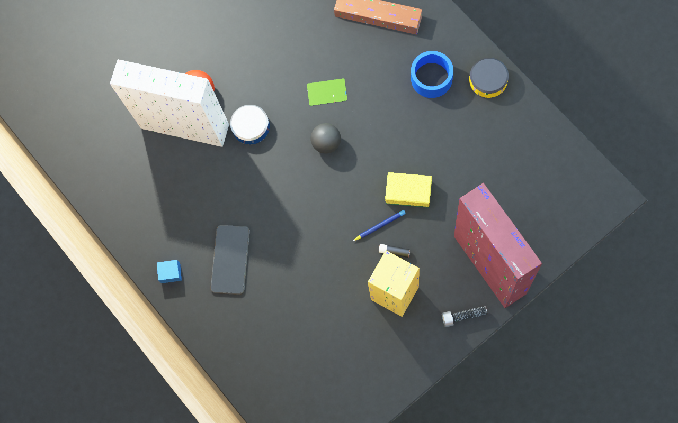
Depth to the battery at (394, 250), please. Around 2.38 meters.
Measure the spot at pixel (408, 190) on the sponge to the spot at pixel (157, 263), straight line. Around 0.56 meters.
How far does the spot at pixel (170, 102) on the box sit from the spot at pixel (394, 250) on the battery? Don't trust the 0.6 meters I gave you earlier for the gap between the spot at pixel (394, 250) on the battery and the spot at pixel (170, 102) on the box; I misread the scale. Around 0.57 meters.
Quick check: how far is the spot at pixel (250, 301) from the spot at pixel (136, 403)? Around 0.99 meters.
